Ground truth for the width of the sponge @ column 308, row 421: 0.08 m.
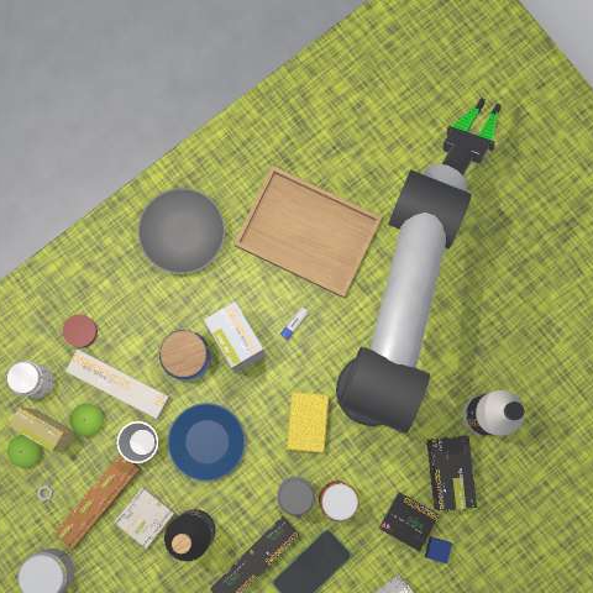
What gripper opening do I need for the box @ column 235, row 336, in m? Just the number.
0.08
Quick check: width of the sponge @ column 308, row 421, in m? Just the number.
0.08
